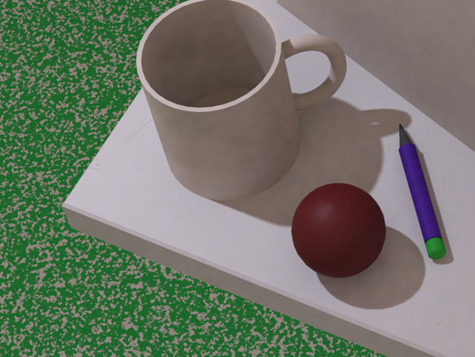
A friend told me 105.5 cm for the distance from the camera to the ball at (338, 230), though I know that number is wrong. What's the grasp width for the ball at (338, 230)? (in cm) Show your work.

Distance ≈ 95.4 cm
Edge pixels: (293, 215), (383, 245)
Size in pixels = √((383 − 293)² + (245 − 215)²) = 95 px
Focal length ≈ 1650 px
True size = distance × size in pixels ÷ focal length = 95.4 × 95 ÷ 1650 = 5.5 cm
